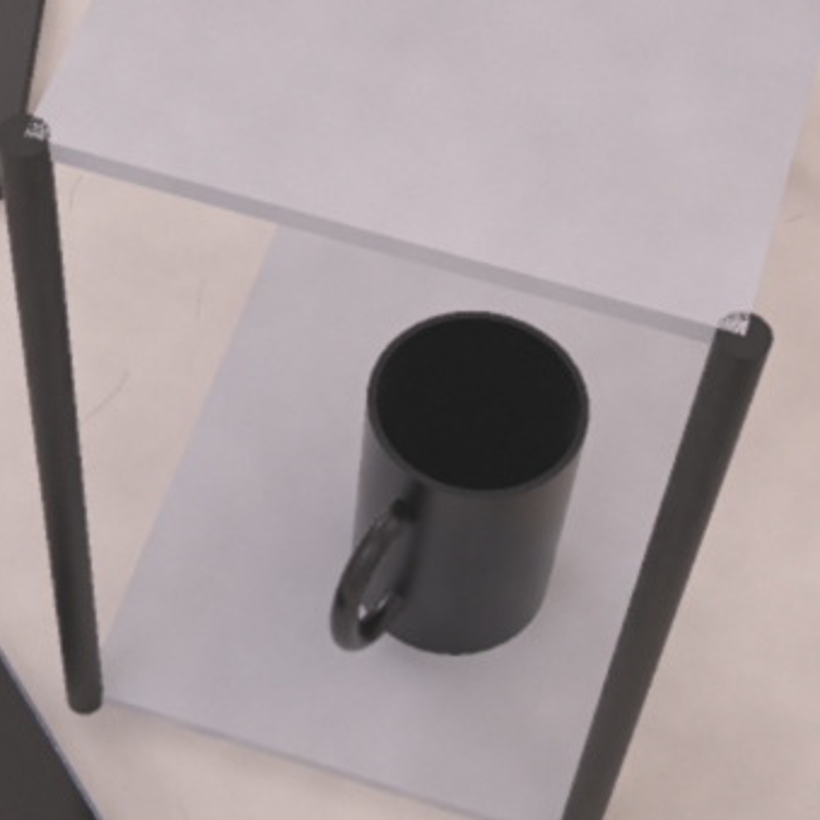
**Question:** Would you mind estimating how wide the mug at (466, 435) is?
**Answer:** Close to 0.07m.

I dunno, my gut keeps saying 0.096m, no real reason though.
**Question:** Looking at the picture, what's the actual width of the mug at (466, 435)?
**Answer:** I'd say 0.07m.

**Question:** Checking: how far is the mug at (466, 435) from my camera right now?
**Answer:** Somewhere near 0.855m.

